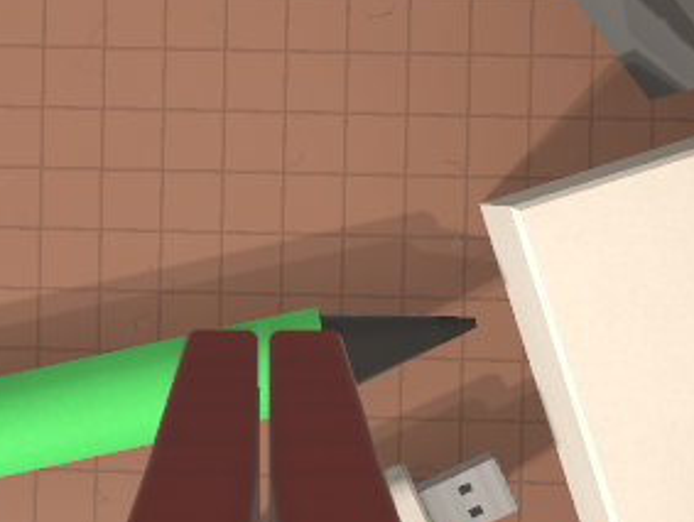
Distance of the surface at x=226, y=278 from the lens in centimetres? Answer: 16.8 cm
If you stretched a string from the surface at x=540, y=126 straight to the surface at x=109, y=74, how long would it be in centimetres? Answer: 6.5 cm
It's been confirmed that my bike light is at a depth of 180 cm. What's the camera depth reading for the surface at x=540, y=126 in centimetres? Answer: 16.8 cm
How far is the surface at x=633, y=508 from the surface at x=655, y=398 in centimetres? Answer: 1.4 cm
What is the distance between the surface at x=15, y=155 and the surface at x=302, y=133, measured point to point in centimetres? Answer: 4.3 cm
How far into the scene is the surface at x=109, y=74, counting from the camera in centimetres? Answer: 16.5 cm
